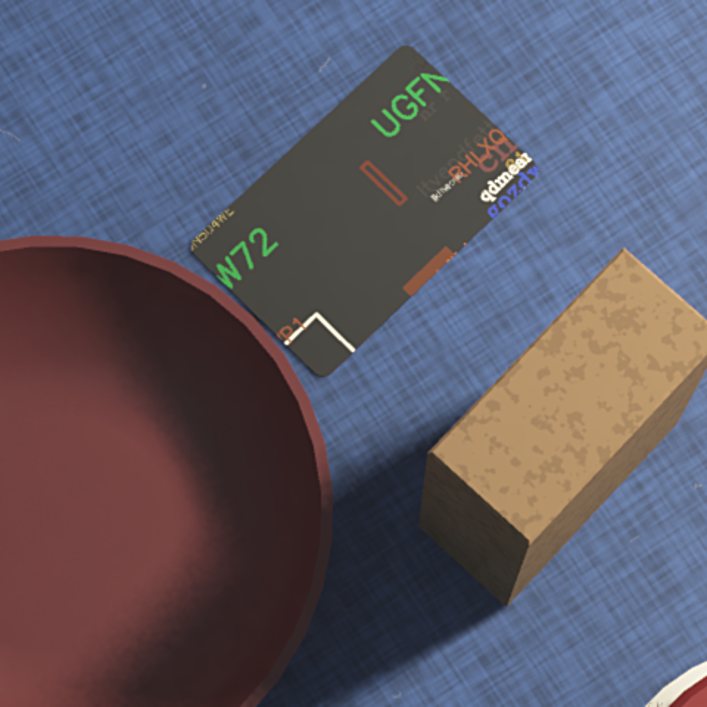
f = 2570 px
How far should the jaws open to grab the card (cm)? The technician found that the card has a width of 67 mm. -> According to the information above, 6.7 cm.
